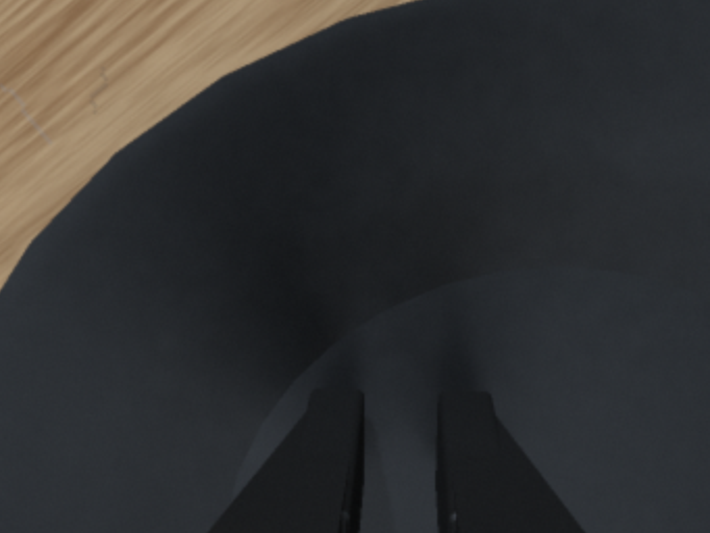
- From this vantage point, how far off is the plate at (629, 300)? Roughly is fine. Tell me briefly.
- The camera is separated from the plate at (629, 300) by 0.12 m.
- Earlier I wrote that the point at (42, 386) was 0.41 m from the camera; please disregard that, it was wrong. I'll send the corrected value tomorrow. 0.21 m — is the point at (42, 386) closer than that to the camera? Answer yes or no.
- Yes
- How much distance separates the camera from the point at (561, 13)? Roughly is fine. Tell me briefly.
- The point at (561, 13) has a depth from the camera of 0.1 m.
